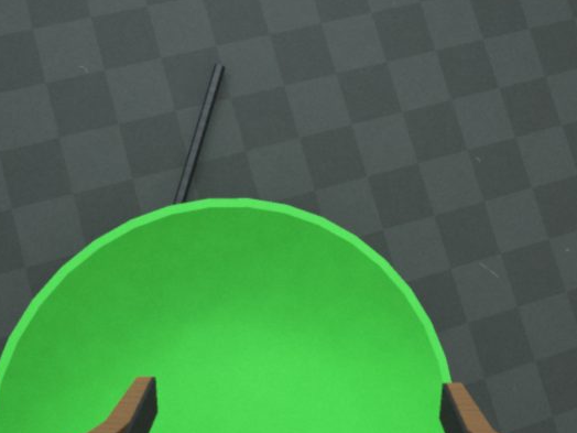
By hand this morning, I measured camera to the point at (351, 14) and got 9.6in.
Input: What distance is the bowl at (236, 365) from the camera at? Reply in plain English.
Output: It's 8.5in away.
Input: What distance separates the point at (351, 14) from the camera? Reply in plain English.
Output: Depth: 9.6in.
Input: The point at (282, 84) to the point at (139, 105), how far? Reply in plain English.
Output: 2.5in
